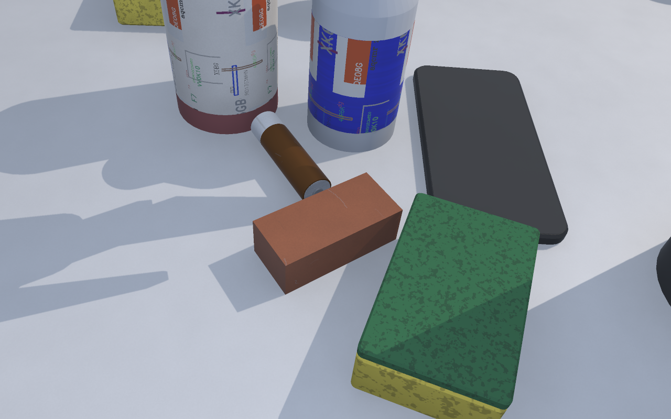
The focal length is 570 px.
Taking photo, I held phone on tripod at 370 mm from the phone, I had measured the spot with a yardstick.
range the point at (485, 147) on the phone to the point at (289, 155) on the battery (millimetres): 128
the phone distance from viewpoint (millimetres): 370
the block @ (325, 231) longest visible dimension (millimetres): 76
